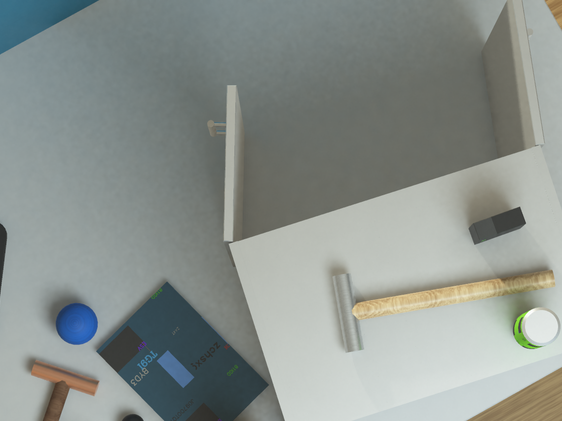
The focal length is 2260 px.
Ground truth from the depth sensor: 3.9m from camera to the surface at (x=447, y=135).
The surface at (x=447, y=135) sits 3.9m from the camera.
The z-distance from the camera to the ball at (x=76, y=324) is 3.8m.
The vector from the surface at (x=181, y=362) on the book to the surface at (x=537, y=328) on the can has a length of 0.86m.
